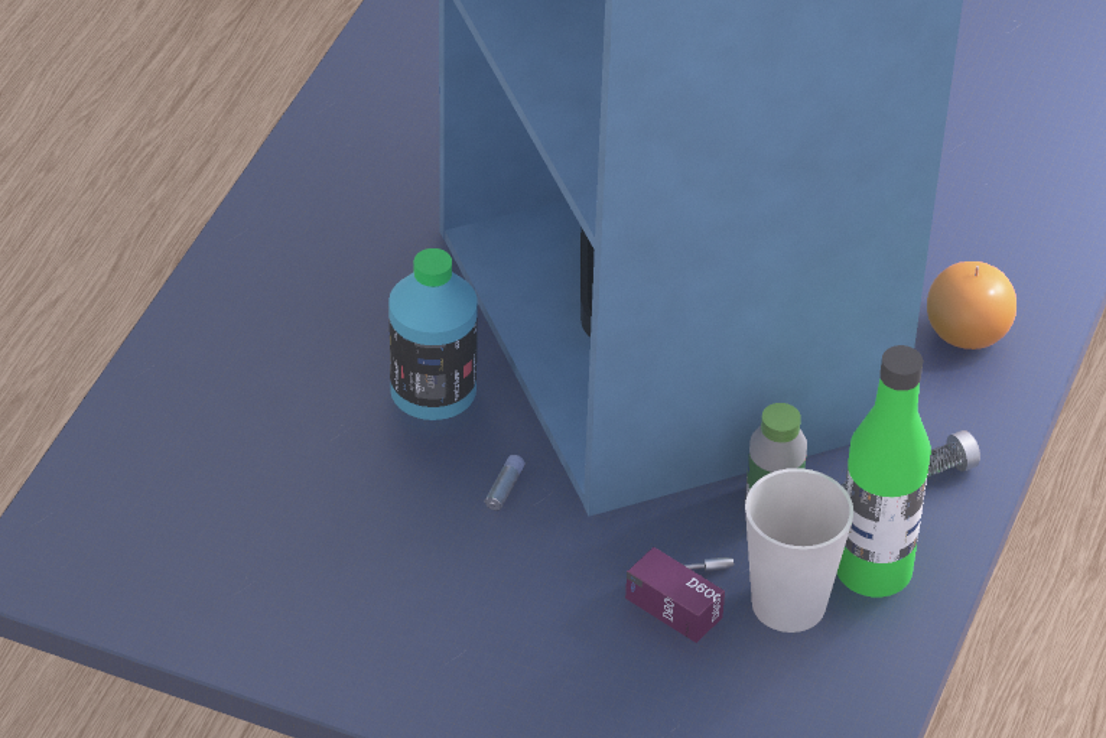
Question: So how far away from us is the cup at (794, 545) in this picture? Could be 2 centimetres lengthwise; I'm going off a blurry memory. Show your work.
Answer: Real size ≈ 12.4 cm
Edge pixels: (799, 468), (799, 630)
Size in the image = 630 - 468 = 162 px
Focal length ≈ 3440 px
Distance from the camera = focal length * real size / size in the image = 3440 * 12.4 / 162 = 263.3 cm
